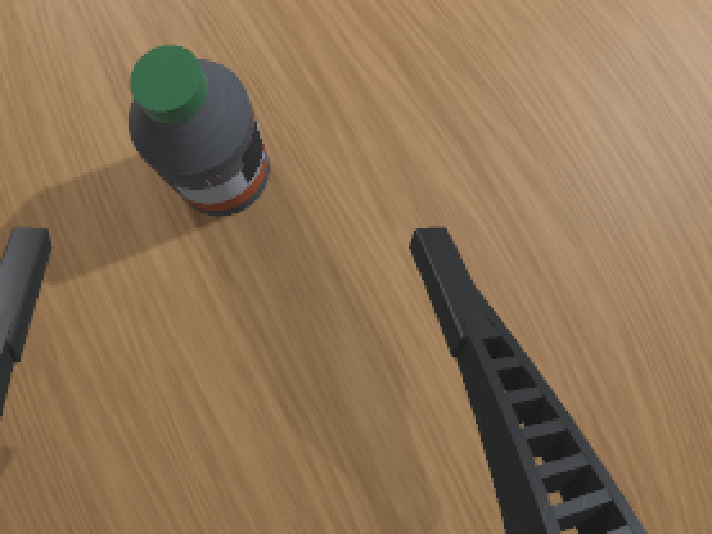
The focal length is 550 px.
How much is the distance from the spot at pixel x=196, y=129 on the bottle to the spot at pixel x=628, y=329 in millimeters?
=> 281 millimeters
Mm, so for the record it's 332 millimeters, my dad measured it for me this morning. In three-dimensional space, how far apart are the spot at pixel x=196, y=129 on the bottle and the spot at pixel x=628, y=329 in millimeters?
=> 332 millimeters
